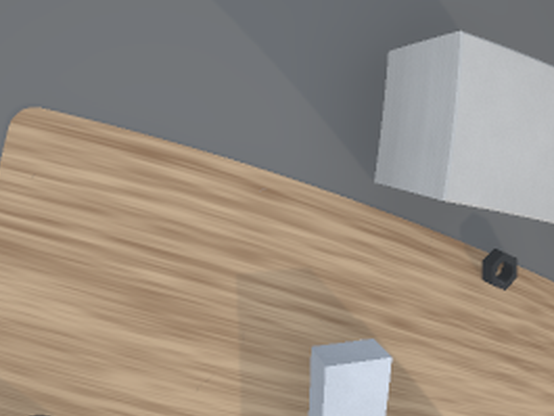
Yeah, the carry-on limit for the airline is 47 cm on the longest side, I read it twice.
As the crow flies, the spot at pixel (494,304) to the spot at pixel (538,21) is 13.8 cm.
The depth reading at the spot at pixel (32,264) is 17.7 cm.
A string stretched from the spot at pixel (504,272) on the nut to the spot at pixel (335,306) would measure 8.8 cm.
